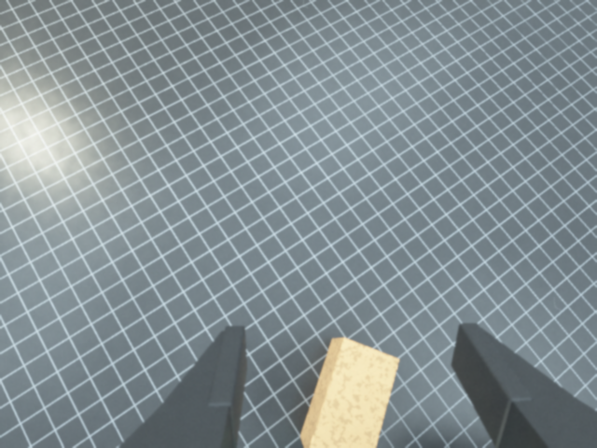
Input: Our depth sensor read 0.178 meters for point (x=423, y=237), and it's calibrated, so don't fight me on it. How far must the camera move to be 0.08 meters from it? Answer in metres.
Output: 0.098 meters
